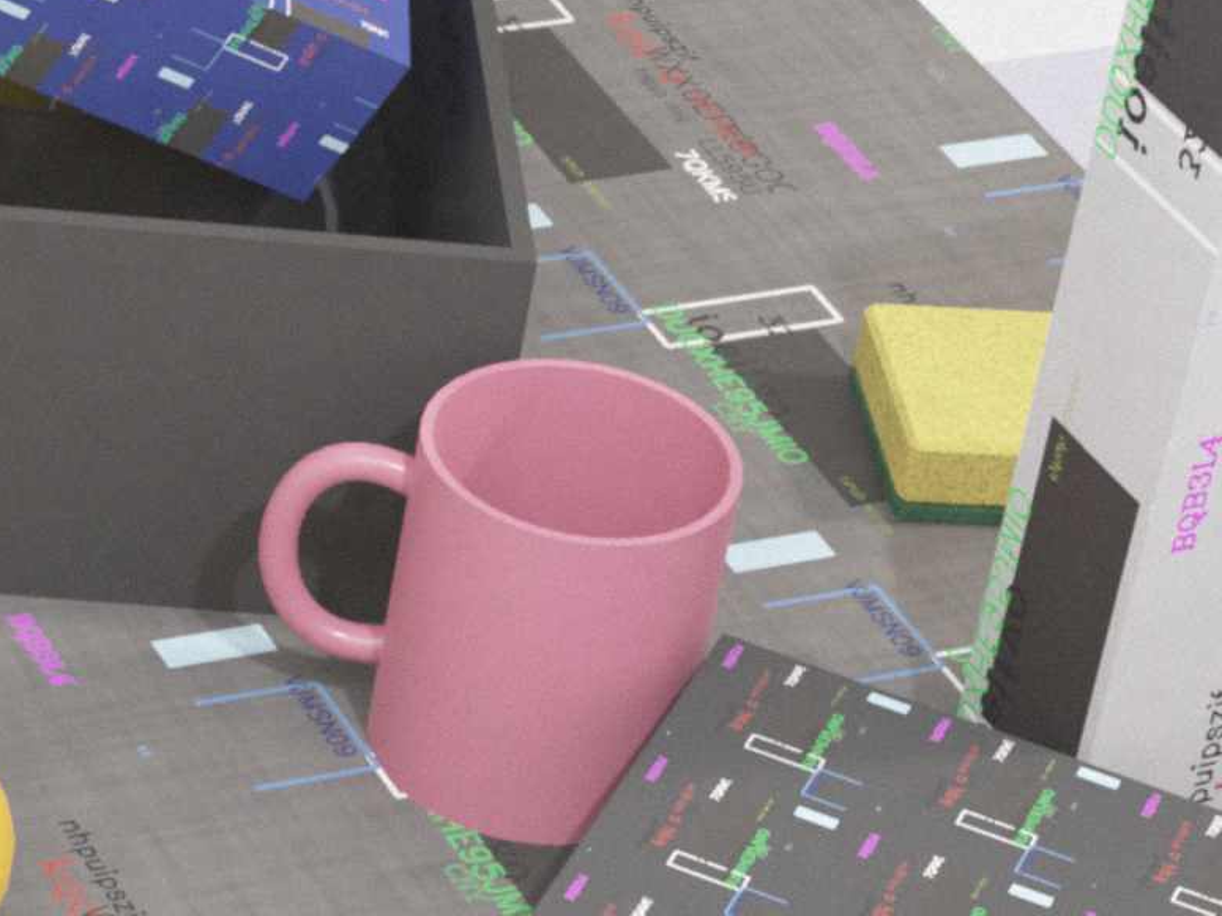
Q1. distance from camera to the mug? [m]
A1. 1.72

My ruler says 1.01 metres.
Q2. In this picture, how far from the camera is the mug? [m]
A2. 1.01

